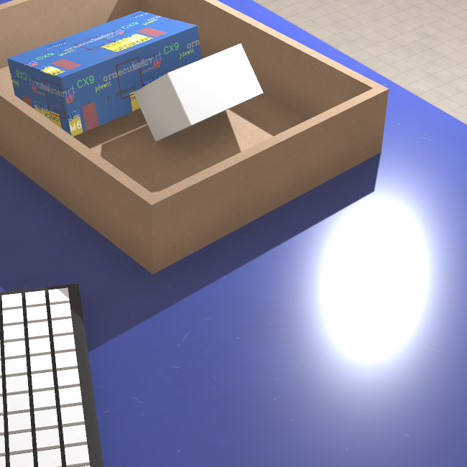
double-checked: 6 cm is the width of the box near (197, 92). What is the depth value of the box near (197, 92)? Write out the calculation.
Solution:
Physical span = 6.0 cm (as stated)
Opposite edges: (186, 65), (209, 117)
Span in pixels = sqrt((209 - 186)**2 + (117 - 65)**2) = 57 px
Focal length ~ 1110 px
Distance from the camera = focal length * physical span / span in pixels = 1110 * 6.0 / 57 = 116.8 cm
